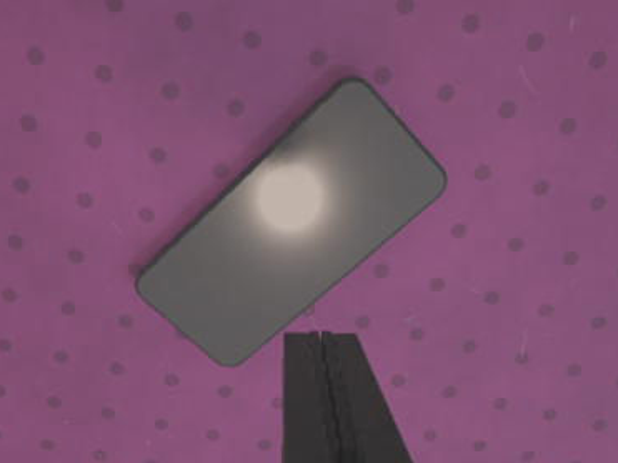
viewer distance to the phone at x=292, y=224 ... 23 cm.
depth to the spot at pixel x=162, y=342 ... 25.4 cm.
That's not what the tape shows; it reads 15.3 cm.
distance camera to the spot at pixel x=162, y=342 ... 15.3 cm.
